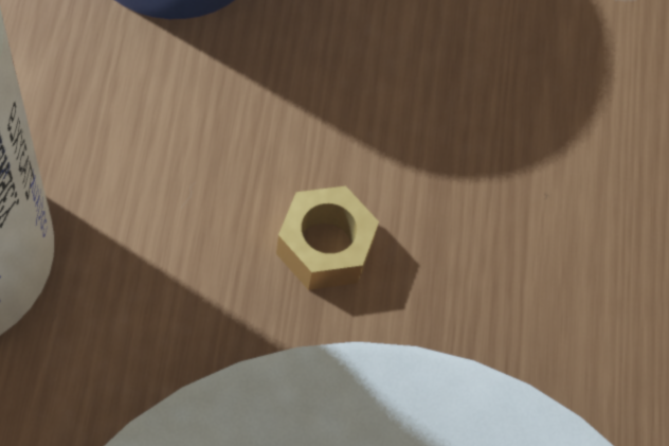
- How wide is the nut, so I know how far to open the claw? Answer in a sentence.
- I'd estimate 1 in.
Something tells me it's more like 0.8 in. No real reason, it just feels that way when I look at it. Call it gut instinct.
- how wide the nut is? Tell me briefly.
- Somewhere near 1 in.
